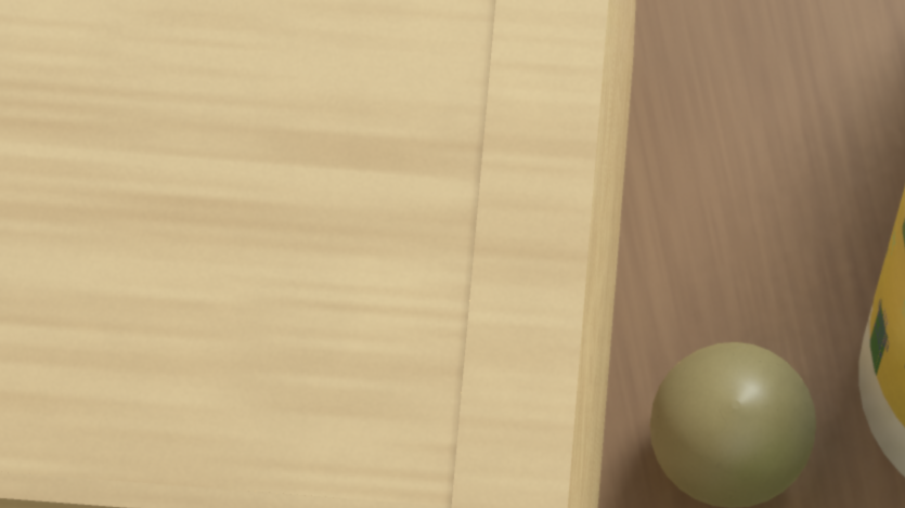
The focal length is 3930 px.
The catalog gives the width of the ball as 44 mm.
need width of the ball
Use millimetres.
44 mm
